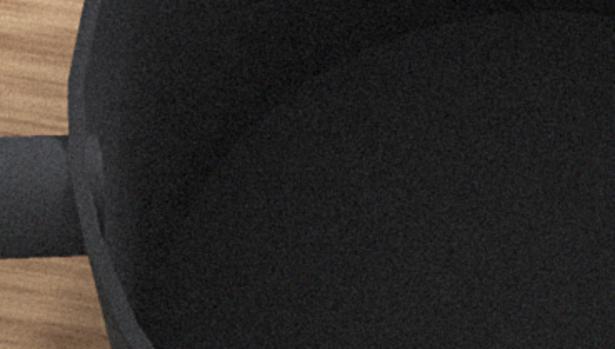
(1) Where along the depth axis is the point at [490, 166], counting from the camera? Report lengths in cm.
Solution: The distance from the camera to the point at [490, 166] is 52 cm.
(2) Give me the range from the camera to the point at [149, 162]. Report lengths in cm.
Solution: The distance from the camera to the point at [149, 162] is 47.2 cm.
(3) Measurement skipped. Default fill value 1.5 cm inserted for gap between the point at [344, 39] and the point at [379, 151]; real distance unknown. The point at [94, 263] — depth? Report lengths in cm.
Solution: The point at [94, 263] is at a depth of 38.2 cm.
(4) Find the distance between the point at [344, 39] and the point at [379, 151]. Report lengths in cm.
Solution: Taking depth into account, the point at [344, 39] and the point at [379, 151] are 2.8 cm apart.
